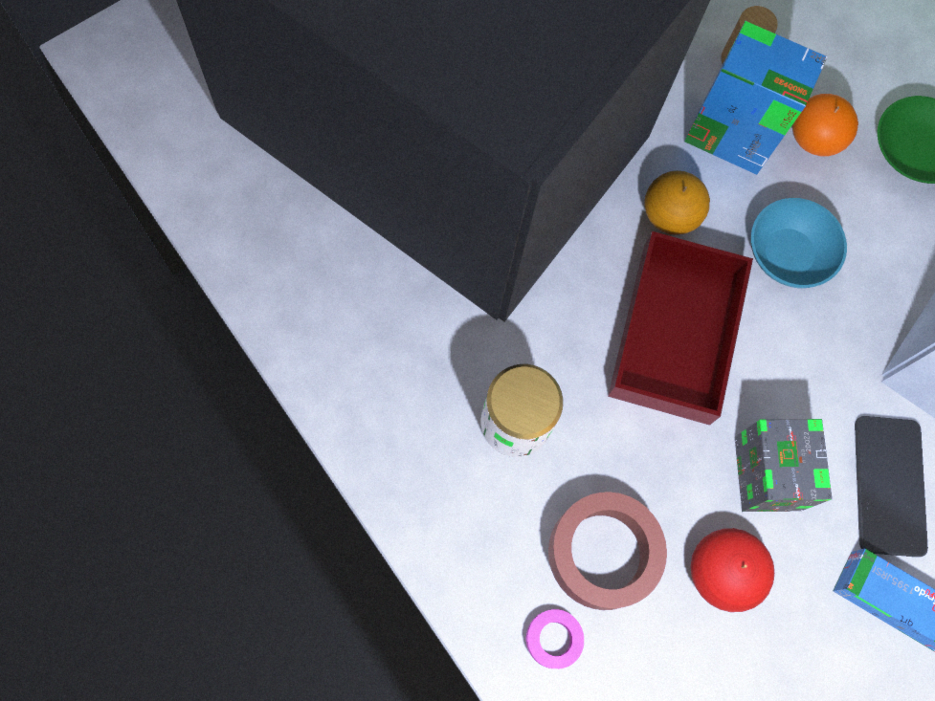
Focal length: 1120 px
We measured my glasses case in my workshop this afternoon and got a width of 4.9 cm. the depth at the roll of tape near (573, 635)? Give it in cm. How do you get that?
True size ≈ 5.6 cm
Endpoints: (526, 639), (584, 639)
Size in the image = 584 − 526 = 58 px
Distance from the camera = focal length × true size / size in the image = 1120 × 5.6 / 58 = 108.1 cm
